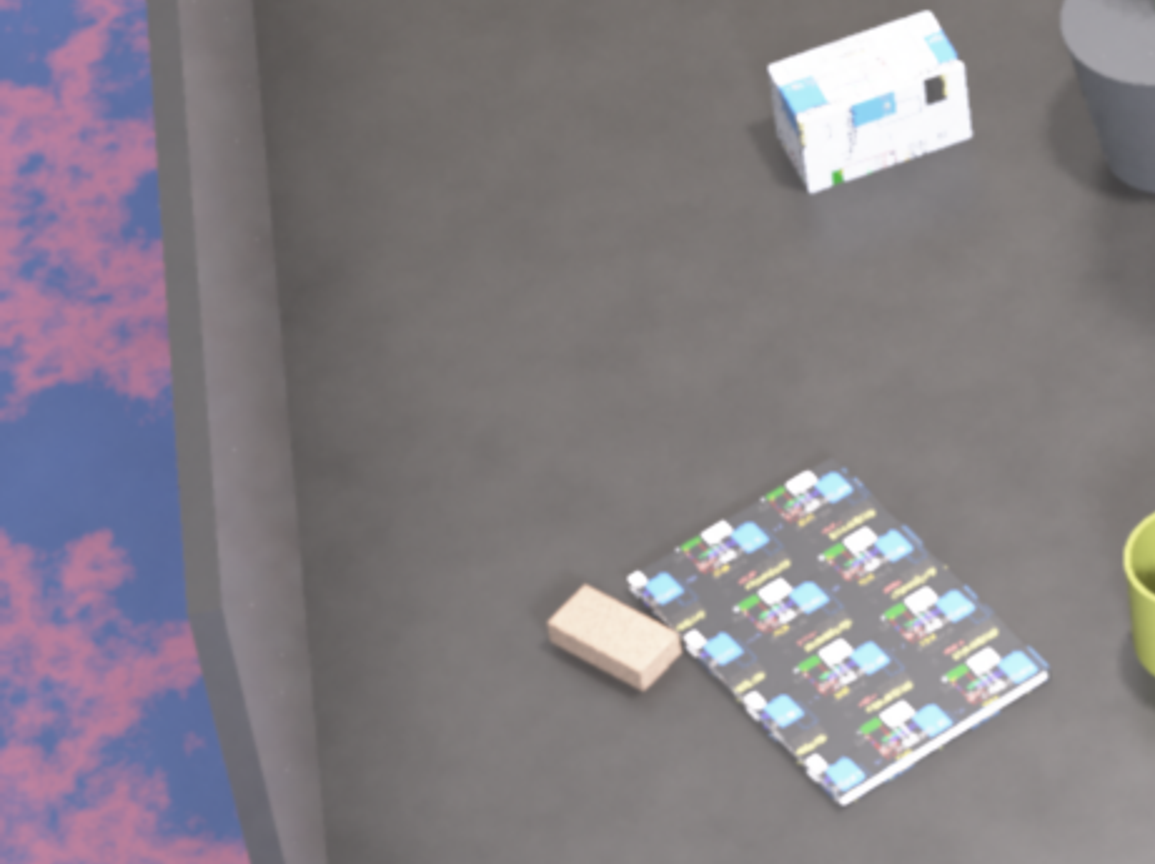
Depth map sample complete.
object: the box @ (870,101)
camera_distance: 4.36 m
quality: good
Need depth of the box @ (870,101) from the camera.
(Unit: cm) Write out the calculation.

Depth: about 436.0 cm (your figure)
So the depth is 436.0 cm.
